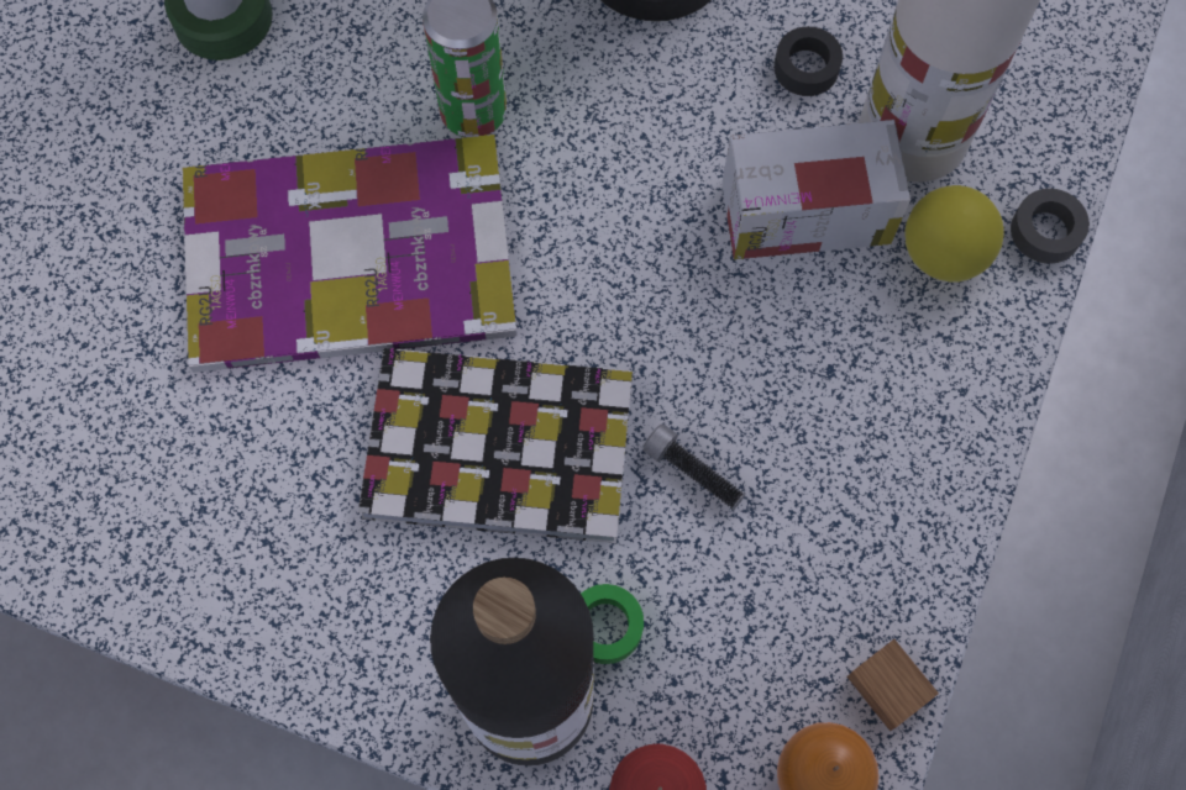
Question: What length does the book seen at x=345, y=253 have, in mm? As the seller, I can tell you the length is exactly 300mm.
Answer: 300mm.

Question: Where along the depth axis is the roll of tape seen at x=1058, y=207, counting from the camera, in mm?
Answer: 1405mm.

